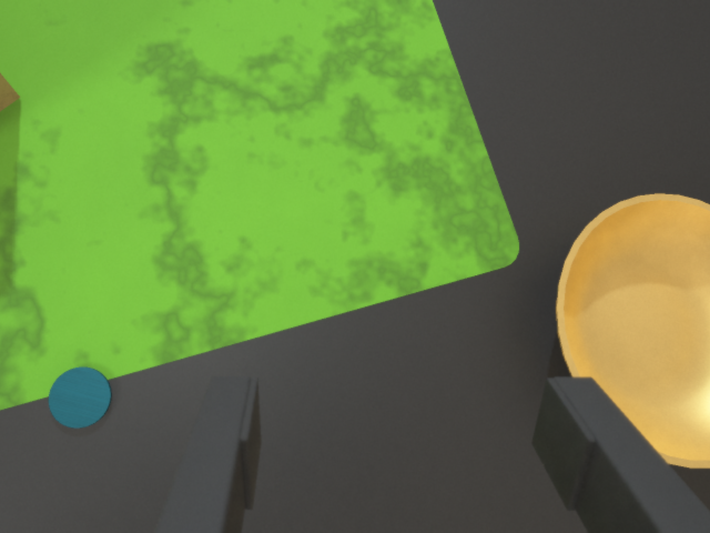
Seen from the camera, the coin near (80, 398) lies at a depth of 19.3 cm.
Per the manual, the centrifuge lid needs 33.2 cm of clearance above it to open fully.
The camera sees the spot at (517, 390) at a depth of 23.5 cm.
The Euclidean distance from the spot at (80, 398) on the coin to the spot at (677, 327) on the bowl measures 26.8 cm.
